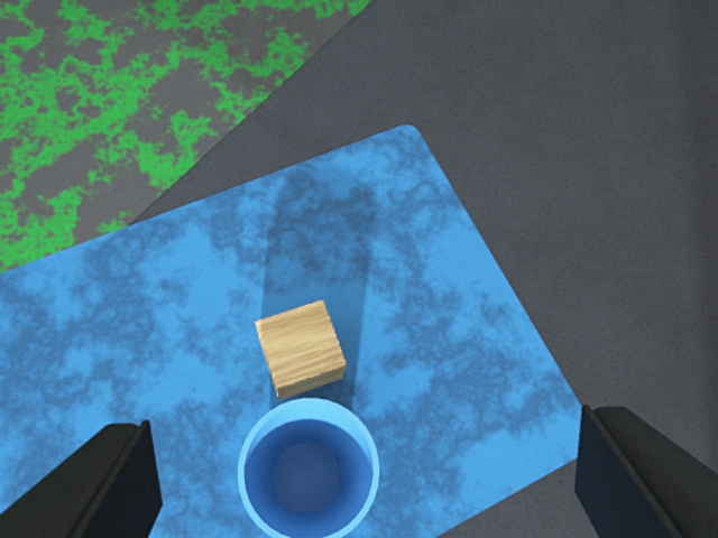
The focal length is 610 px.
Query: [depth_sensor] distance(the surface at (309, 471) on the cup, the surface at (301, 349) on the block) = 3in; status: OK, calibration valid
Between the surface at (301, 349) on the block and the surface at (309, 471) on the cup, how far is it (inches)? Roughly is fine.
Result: I'll go with the given 3in.
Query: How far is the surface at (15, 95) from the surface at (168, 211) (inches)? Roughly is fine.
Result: 47in
